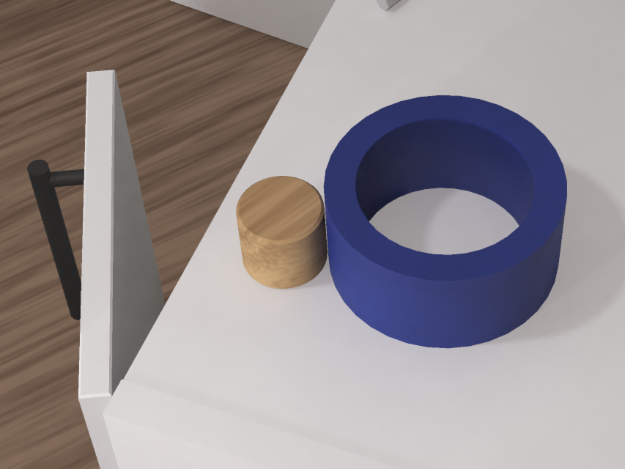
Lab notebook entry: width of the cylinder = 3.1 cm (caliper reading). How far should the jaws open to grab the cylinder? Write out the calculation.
Actual size ≈ 3.1 cm (from the question)
So the width is 3.1 cm.
